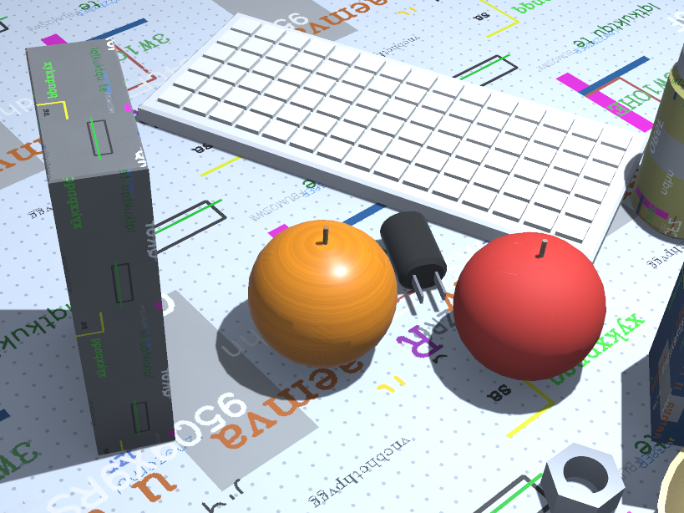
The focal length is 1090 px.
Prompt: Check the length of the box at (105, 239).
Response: 190 mm

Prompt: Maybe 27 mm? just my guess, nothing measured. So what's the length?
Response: 190 mm

